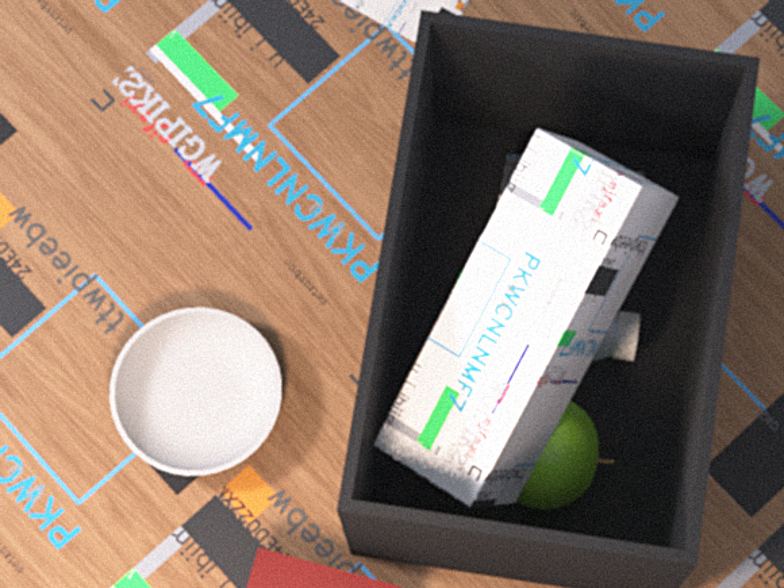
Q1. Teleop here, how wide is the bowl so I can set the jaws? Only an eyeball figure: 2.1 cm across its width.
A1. 10.8 cm

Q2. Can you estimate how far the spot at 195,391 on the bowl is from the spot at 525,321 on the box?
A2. 25.9 cm

